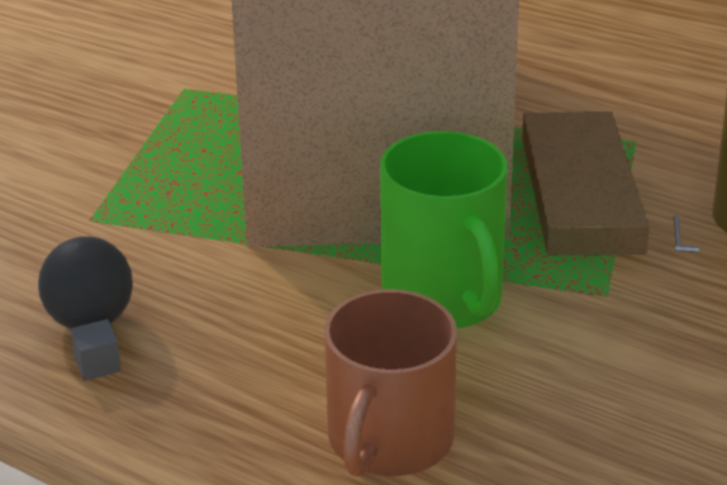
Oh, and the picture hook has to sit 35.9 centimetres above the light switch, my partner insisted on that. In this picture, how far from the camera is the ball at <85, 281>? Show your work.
Actual span ≈ 6.4 cm
Edge pixels: (38, 287), (131, 275)
Span in the image = √((131 − 38)² + (287 − 275)²) = 94 px
Focal length ≈ 1500 px
Depth = focal length × actual span / span in the image = 1500 × 6.4 / 94 = 102.1 cm
